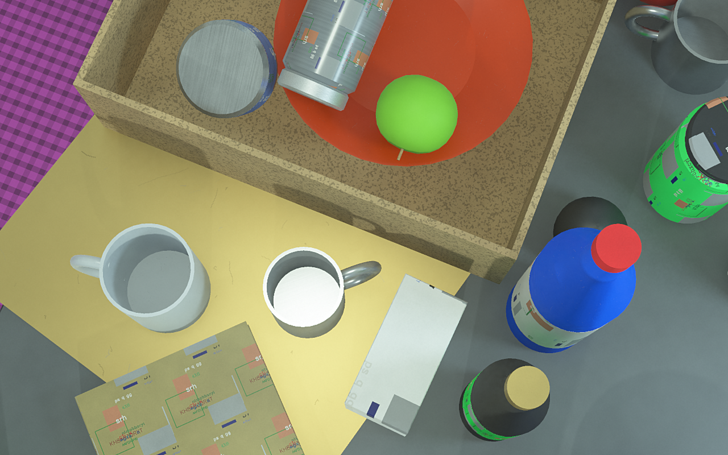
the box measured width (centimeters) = 5.8
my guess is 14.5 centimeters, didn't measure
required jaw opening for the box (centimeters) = 5.8
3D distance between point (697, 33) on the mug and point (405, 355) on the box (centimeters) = 43.3
